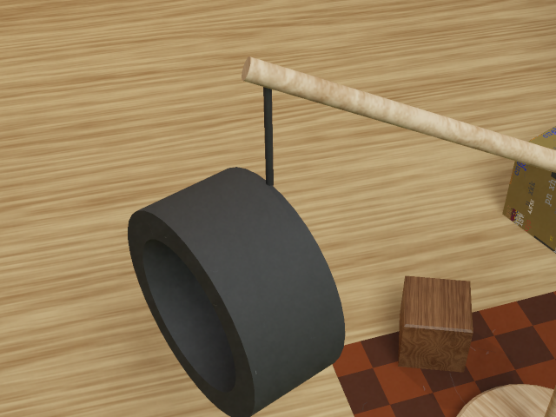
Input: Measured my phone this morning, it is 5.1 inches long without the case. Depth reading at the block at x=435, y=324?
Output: Somewhere near 22.8 inches.
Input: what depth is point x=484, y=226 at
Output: Around 28.4 inches.
